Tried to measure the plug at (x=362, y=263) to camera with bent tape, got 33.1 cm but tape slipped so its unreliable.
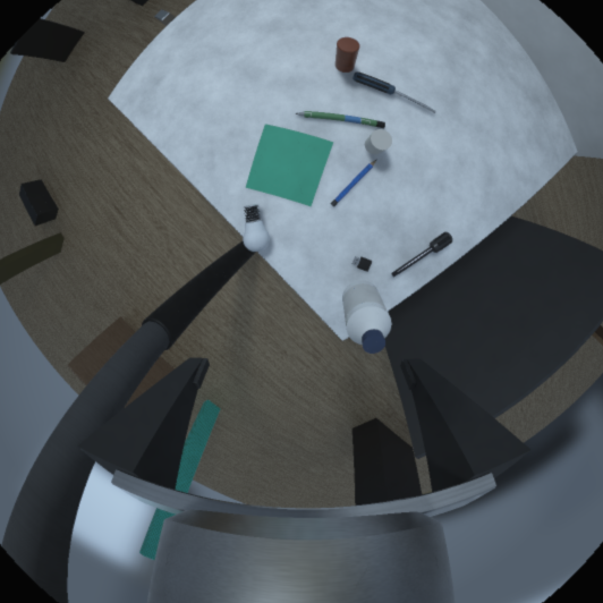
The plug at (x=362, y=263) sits 37.2 cm from the camera.
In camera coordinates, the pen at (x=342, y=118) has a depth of 27.3 cm.
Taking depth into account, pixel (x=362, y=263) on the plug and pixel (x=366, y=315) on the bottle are 10.3 cm apart.
